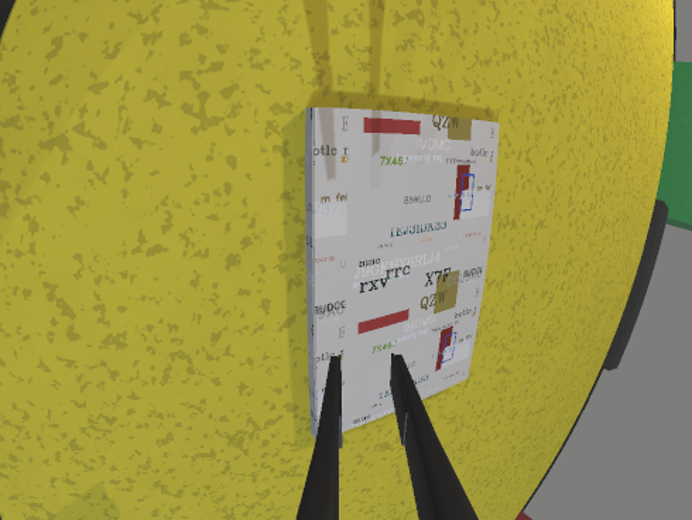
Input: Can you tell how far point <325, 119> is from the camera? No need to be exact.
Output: Around 21 cm.
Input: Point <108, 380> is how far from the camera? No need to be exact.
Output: 20 cm.
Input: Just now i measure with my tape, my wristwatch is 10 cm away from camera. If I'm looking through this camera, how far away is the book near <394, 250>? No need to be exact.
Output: About 26 cm.
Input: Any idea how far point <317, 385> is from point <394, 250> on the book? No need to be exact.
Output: Approximately 11 cm.
